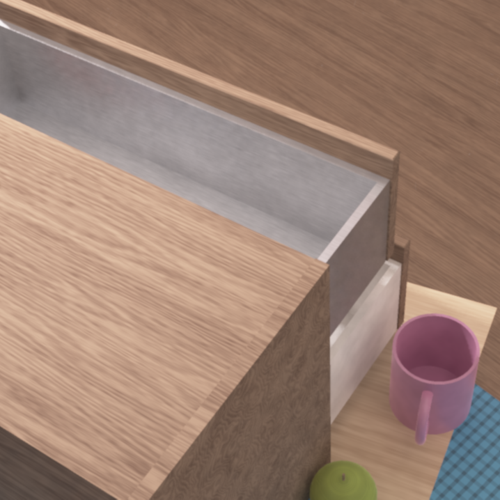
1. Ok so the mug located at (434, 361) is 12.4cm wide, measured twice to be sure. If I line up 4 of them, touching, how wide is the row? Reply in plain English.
It works out to 49.6cm.
